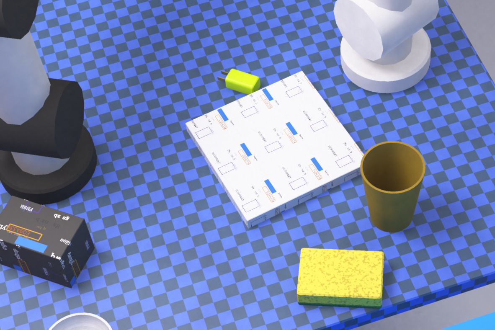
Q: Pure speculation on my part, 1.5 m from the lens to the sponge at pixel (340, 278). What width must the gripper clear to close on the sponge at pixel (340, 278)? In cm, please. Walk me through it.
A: Distance from the camera ≈ 152.7 cm
Edge pixels: (339, 306), (341, 249)
Apparent span = √((341 - 339)² + (306 - 249)²) = 57 px
Focal length ≈ 1160 px
Real span = distance from the camera · apparent span / focal length = 152.7 · 57 / 1160 = 7.5 cm
